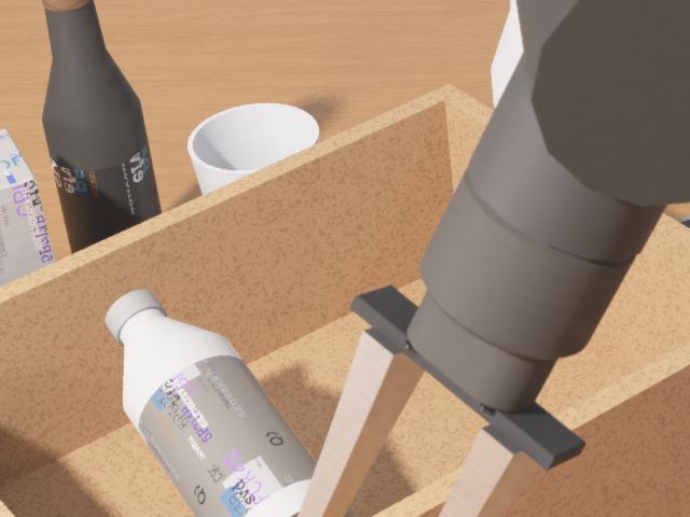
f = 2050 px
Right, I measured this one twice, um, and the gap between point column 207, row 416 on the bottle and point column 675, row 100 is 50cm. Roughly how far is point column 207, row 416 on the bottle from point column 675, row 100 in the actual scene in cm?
50 centimetres.

